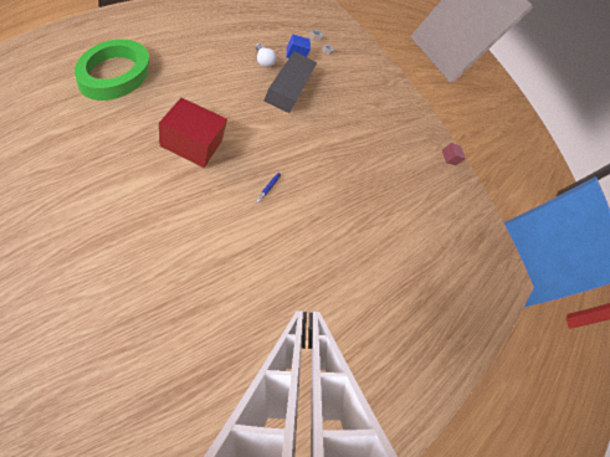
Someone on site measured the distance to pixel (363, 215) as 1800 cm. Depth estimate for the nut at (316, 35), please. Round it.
50 cm

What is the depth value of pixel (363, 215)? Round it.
About 40 cm, going by the photo. Is 1800 cm a typo?

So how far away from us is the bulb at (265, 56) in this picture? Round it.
41 cm

